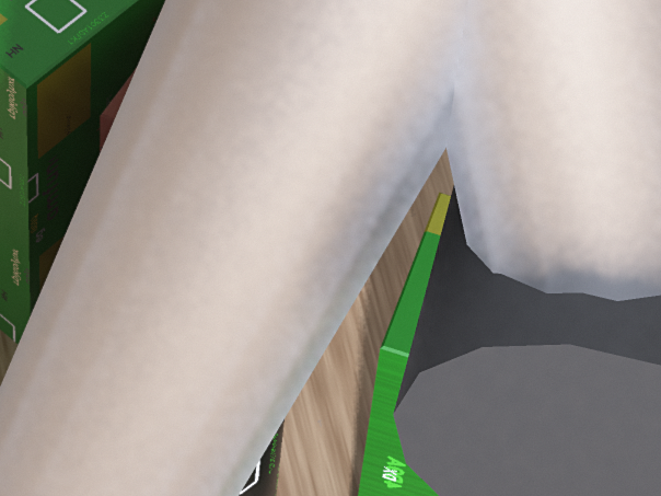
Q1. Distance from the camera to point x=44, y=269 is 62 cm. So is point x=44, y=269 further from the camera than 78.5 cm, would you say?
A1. No

